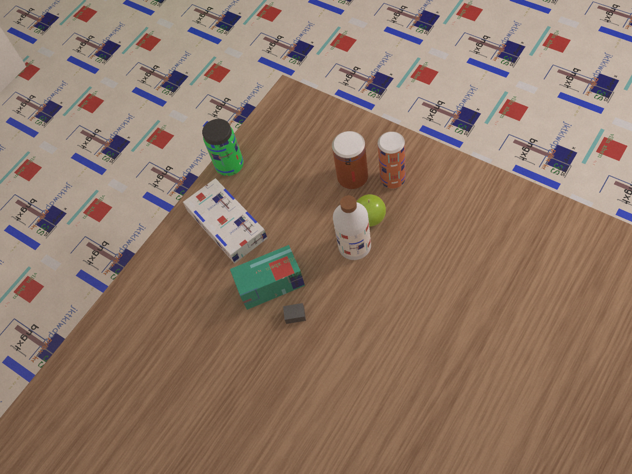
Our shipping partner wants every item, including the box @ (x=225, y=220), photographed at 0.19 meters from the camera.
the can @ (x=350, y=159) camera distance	1.44 meters
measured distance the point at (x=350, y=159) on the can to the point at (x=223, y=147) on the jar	0.27 meters
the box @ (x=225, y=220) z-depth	1.49 meters
